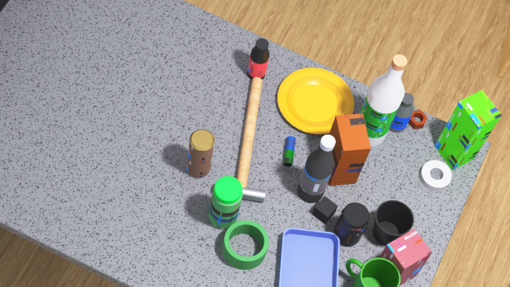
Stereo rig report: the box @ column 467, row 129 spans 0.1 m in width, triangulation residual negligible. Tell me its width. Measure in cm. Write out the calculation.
Real span ≈ 10.0 cm (given)
No estimate is needed, so the answer is 10.0 cm.
